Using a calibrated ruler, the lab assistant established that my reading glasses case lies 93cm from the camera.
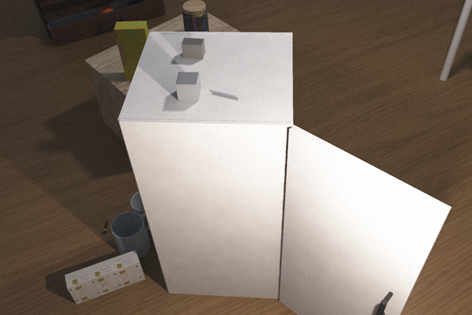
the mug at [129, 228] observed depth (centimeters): 141
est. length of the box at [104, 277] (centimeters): 19
